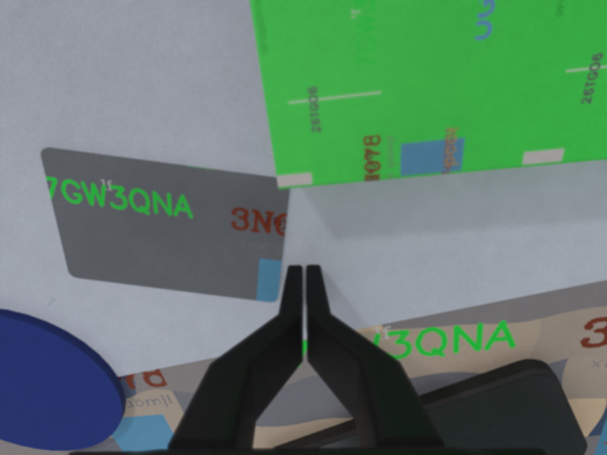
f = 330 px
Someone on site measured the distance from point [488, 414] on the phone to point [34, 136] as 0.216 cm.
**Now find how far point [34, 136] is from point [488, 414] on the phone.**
It looks closer to 0.216 meters, so I'd double-check that 0.216 cm.

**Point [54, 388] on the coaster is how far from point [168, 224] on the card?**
about 0.116 meters

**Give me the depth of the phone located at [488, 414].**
about 0.154 meters

